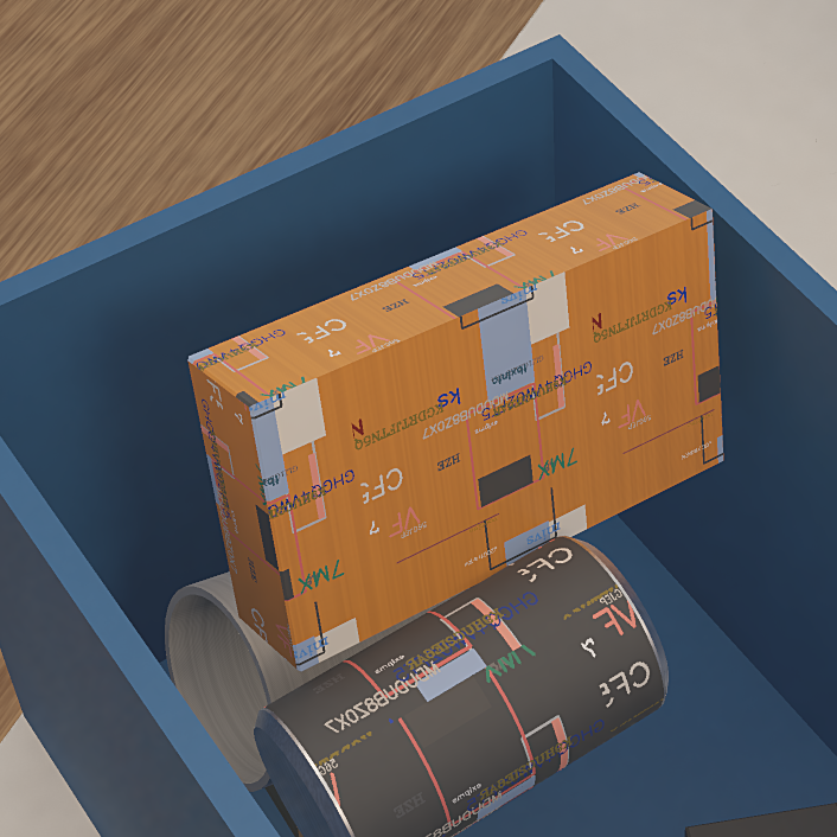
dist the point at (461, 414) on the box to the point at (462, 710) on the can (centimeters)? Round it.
approximately 9 centimeters
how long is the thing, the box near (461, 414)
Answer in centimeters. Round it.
approximately 18 centimeters
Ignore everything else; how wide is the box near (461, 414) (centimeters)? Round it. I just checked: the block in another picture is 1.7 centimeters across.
approximately 10 centimeters
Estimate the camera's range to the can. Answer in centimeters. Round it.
approximately 69 centimeters
